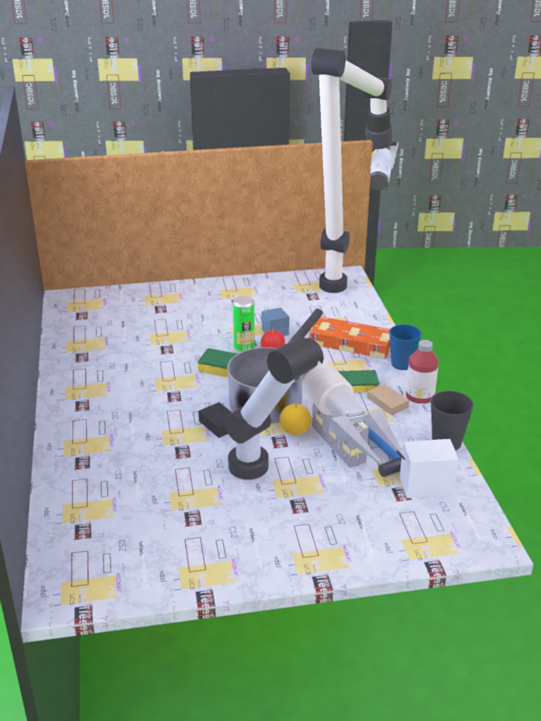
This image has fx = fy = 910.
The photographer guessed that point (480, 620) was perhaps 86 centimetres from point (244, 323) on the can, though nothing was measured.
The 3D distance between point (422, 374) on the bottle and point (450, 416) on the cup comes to 19 centimetres.
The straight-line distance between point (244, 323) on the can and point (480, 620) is 120 centimetres.
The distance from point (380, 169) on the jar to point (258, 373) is 95 centimetres.
